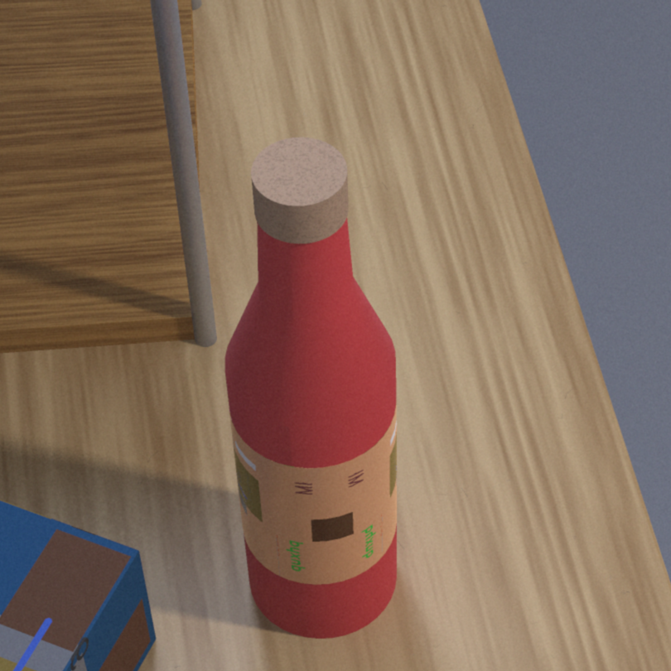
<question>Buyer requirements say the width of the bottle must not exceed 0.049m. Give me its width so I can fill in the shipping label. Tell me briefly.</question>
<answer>Around 0.058m, I'd say.</answer>
